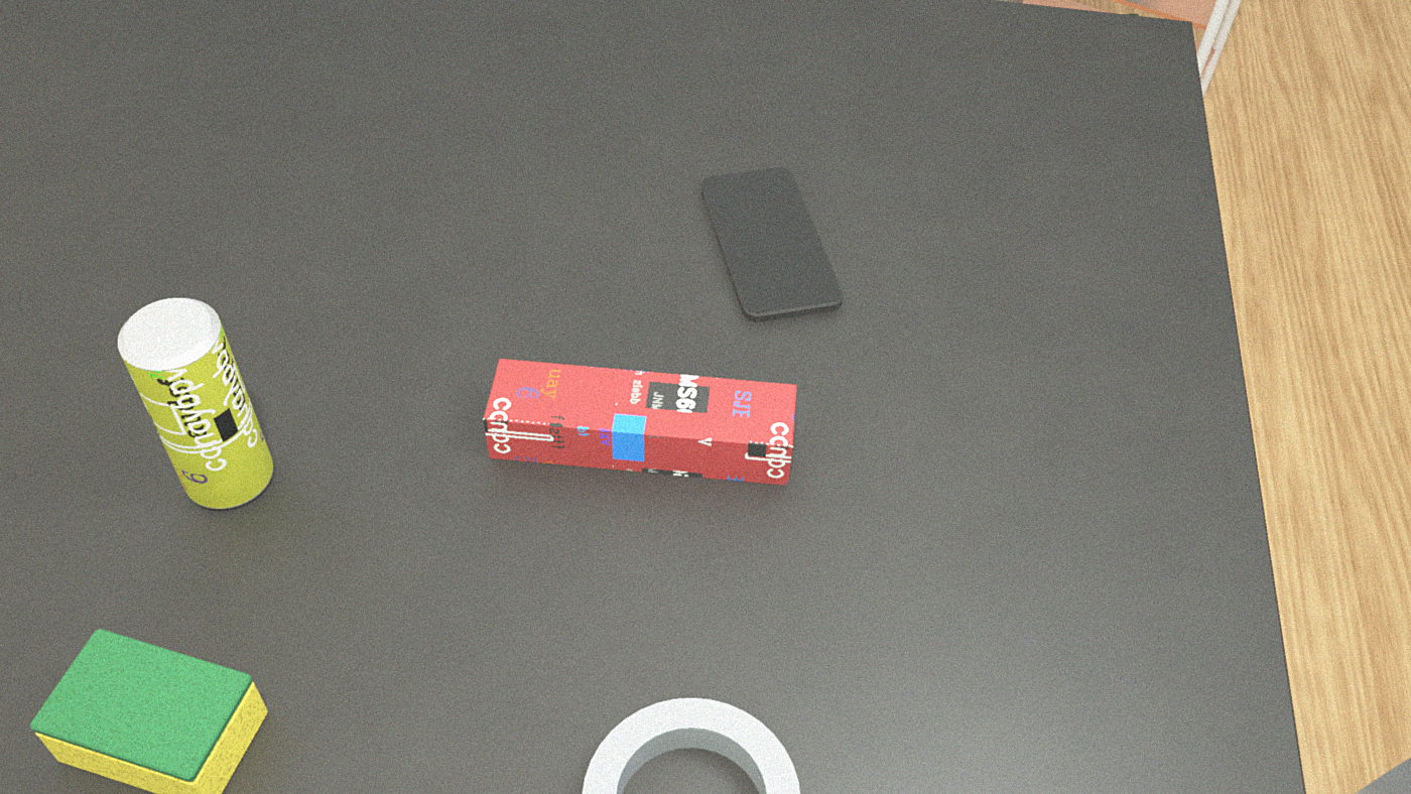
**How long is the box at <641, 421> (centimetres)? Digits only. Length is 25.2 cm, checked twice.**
25.2

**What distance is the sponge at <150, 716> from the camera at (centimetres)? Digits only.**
88.8

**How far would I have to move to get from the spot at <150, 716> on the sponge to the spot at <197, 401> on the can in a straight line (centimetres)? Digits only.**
22.7

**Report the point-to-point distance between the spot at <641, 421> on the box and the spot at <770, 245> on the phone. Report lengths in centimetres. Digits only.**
28.7

